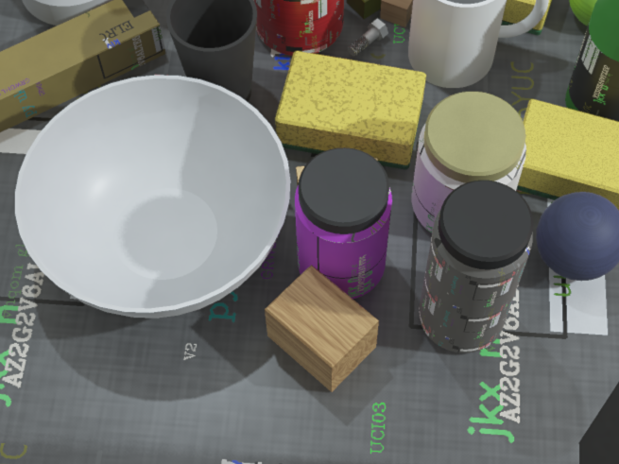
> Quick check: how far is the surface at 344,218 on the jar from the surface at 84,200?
Looks like 233 millimeters.
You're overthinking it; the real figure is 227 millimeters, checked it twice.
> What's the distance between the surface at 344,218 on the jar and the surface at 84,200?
I get 227 millimeters.
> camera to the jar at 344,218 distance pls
It's 715 millimeters away.
